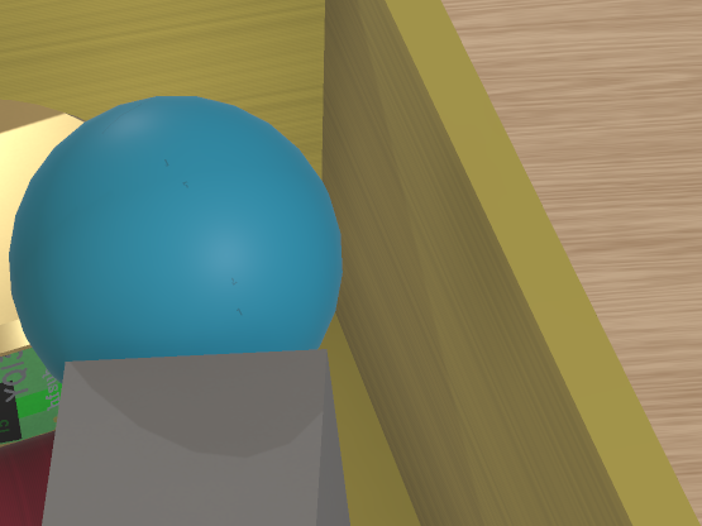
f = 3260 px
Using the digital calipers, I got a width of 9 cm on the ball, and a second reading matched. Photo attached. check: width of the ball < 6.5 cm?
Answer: Nope.
